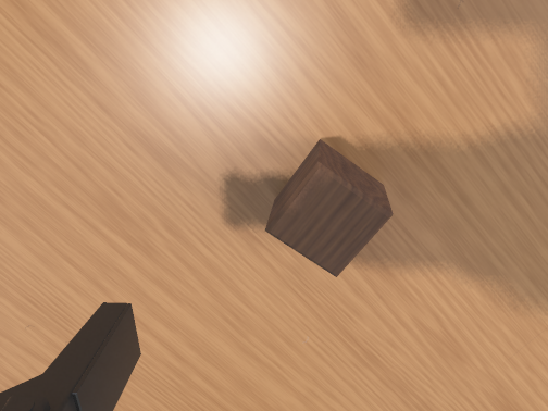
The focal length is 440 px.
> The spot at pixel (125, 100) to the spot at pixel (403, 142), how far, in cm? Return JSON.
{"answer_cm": 11}
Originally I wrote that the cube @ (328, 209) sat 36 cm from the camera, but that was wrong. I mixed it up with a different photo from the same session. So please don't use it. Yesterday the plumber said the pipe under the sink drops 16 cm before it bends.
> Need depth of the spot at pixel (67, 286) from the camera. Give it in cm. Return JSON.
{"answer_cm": 21.4}
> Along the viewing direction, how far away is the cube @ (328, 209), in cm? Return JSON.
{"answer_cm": 14.8}
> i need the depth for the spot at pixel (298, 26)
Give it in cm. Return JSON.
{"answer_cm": 15.6}
